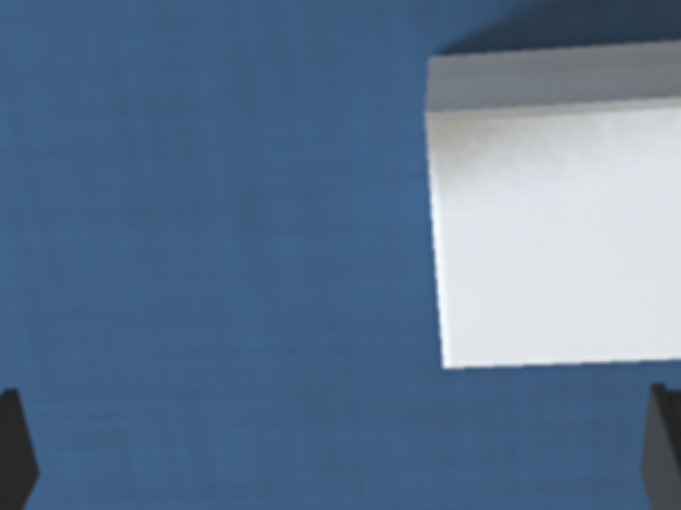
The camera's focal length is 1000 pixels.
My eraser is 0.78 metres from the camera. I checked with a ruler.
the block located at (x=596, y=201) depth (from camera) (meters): 0.119
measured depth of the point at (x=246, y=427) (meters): 0.171
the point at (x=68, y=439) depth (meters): 0.176
